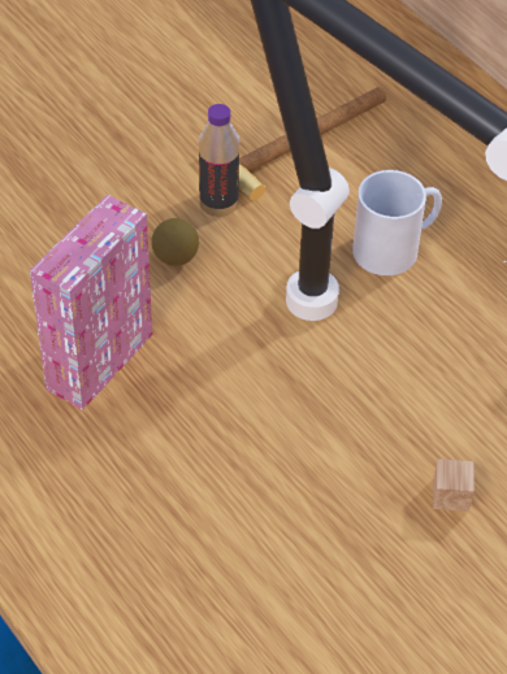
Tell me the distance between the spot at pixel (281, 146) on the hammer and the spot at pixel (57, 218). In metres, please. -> 0.34 meters.
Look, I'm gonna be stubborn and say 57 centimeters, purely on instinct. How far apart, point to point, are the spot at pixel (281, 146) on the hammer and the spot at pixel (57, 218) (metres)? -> 0.34 meters.
